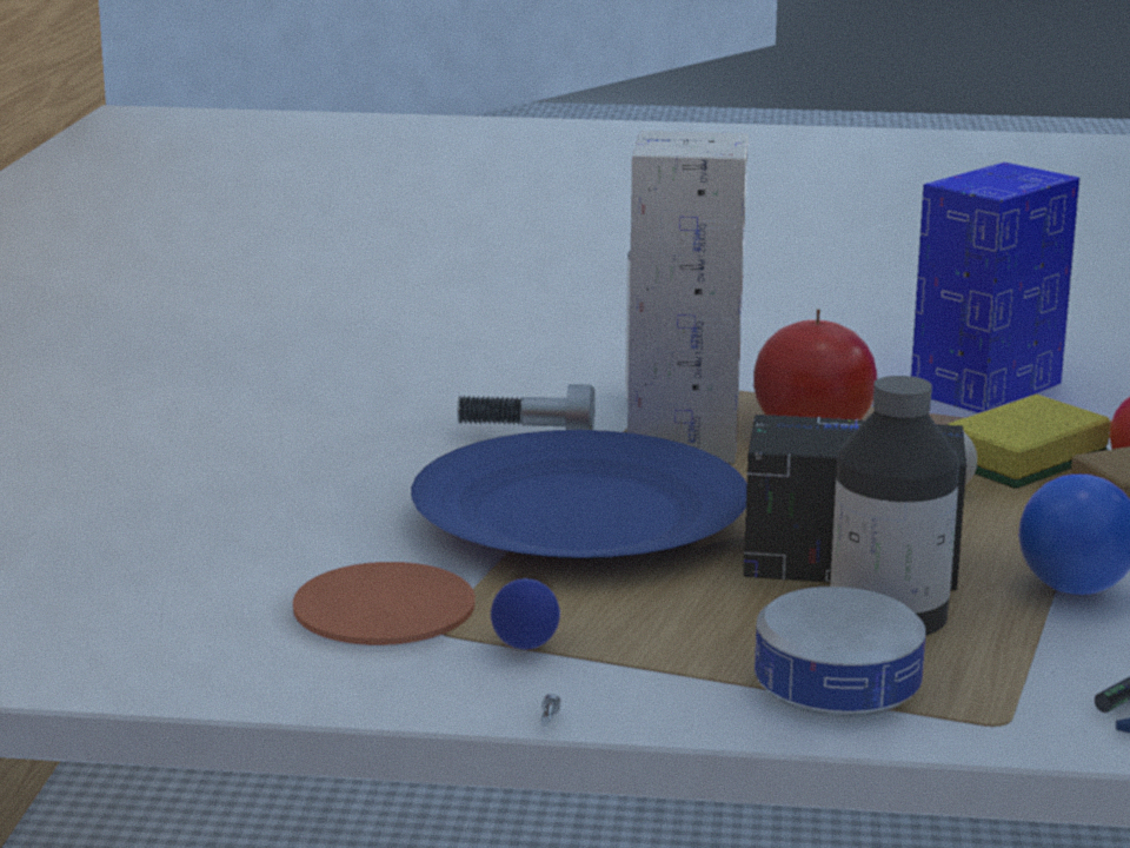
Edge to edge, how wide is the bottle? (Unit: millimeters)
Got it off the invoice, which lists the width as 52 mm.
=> 52 mm.
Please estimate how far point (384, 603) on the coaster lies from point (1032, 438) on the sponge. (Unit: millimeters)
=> Approx. 371 mm.
